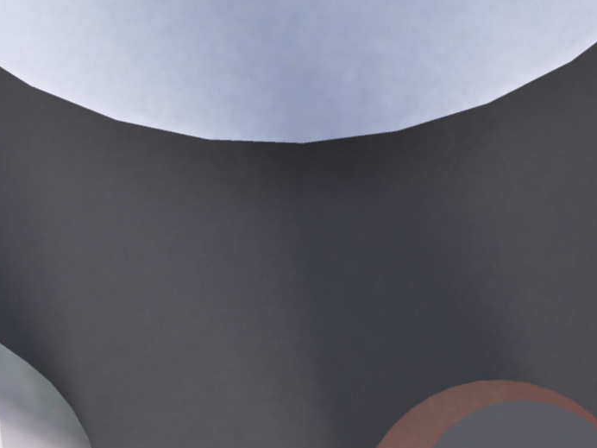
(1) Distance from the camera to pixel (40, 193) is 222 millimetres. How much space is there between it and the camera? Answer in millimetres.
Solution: 222
